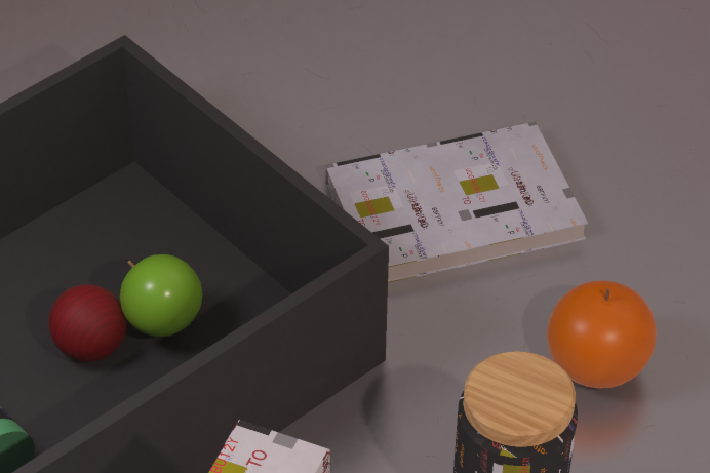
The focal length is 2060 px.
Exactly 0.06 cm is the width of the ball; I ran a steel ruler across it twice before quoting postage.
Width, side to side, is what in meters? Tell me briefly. I think there's been a mix-up: it looks like 0.06 meters, not 0.06 cm.
